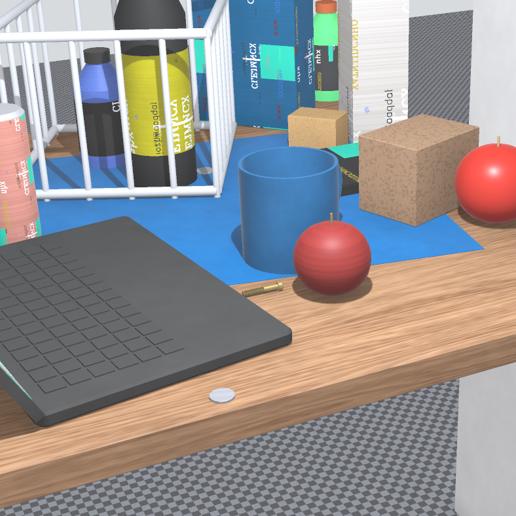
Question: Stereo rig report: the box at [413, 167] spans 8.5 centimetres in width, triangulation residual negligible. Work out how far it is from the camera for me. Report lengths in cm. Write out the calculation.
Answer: True span ≈ 8.5 cm, as given
Opposite edges: (359, 156), (454, 178)
Span in pixels = √((454 − 359)² + (178 − 156)²) = 98 px
Focal length ≈ 1050 px
Depth = focal length × true span ÷ span in pixels = 1050 × 8.5 ÷ 98 = 91.1 cm
